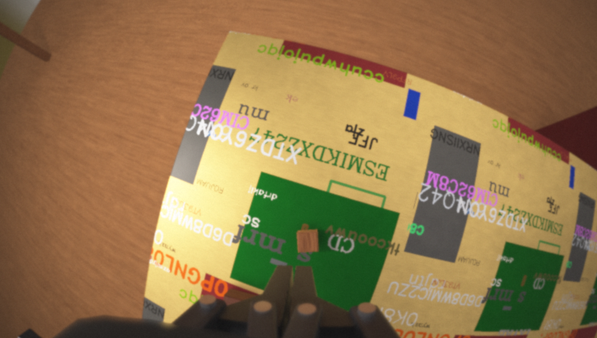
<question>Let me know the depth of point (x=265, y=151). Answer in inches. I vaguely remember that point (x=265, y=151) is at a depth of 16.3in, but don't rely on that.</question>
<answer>12.4in.</answer>
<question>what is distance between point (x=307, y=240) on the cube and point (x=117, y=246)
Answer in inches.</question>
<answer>54.4in.</answer>
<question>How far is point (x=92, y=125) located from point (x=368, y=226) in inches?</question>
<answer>67.8in.</answer>
